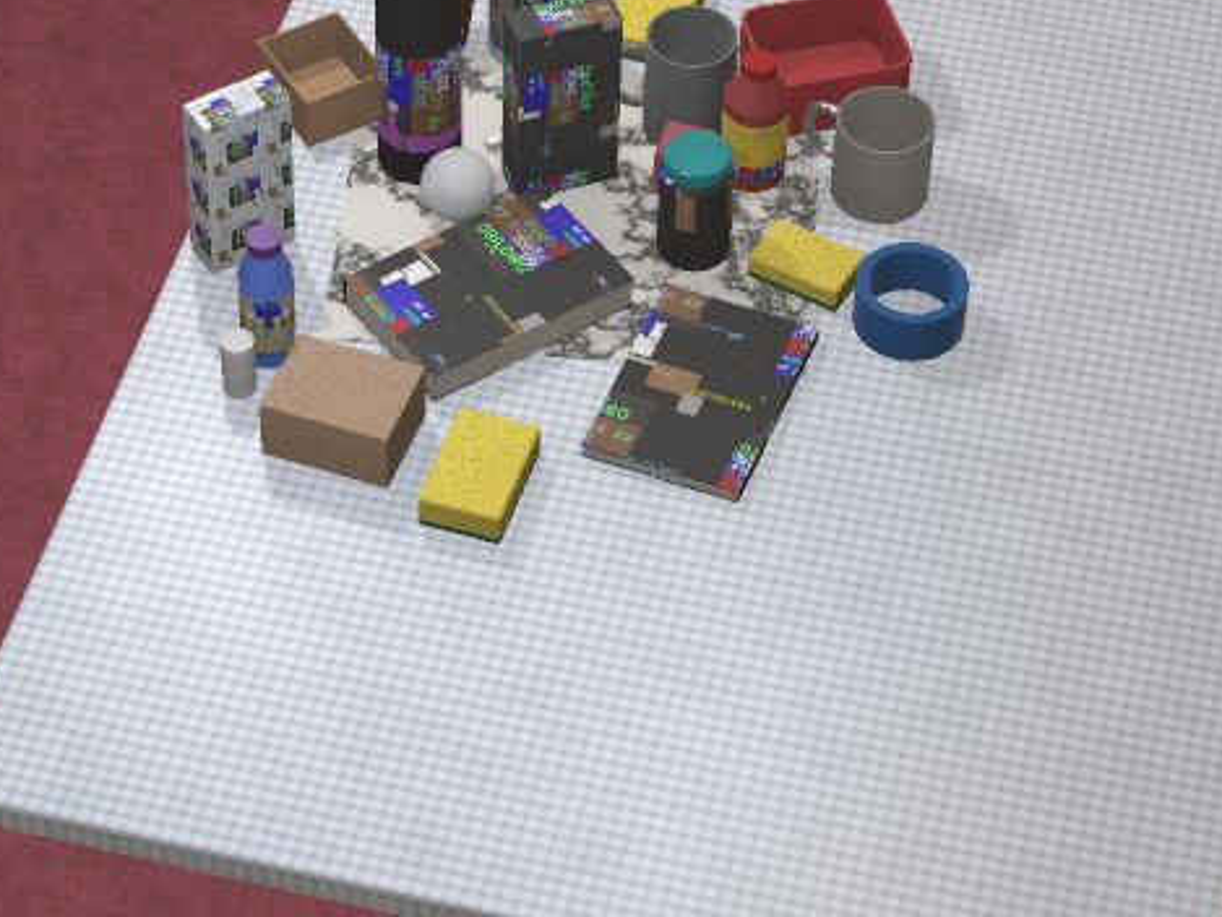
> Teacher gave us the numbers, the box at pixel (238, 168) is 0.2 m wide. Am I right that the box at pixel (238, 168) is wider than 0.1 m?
Yes.
